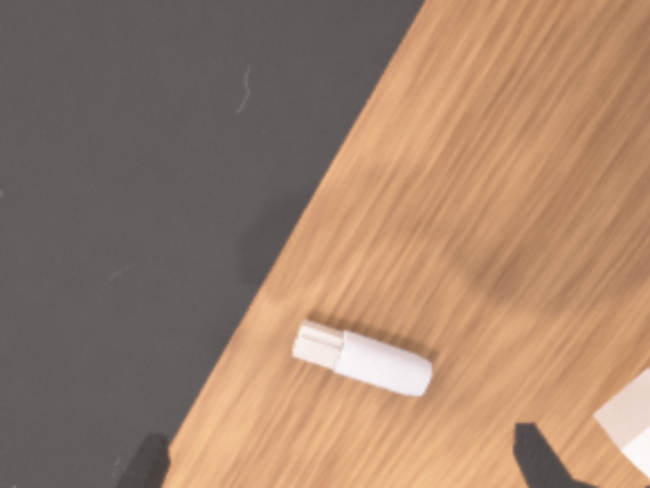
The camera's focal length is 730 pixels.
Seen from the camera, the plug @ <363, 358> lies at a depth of 24.2 centimeters.
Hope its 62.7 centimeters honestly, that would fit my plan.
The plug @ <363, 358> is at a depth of 24.2 centimeters.
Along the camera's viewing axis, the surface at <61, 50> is 23 centimeters out.
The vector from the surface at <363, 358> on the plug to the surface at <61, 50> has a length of 13.3 centimeters.
